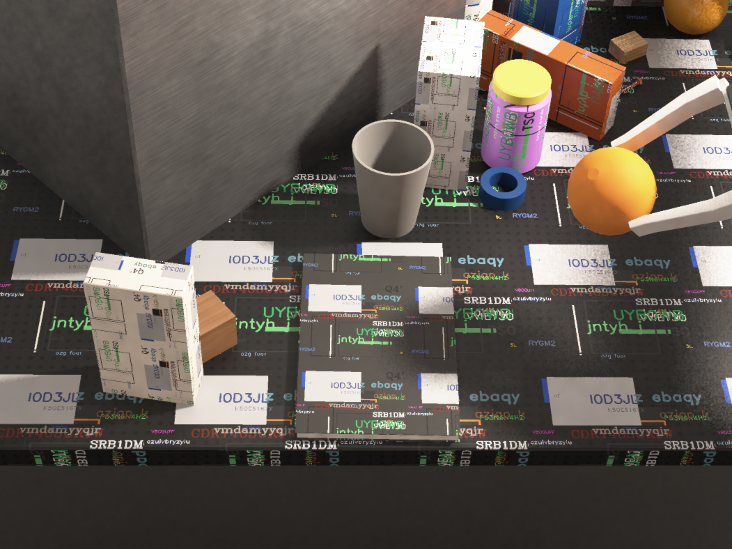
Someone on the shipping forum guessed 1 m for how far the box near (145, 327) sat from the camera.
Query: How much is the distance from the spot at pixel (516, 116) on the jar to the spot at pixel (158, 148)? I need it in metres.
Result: Roughly 0.4 m.
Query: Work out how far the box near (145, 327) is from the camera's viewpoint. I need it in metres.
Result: The box near (145, 327) sits about 1.22 m away.
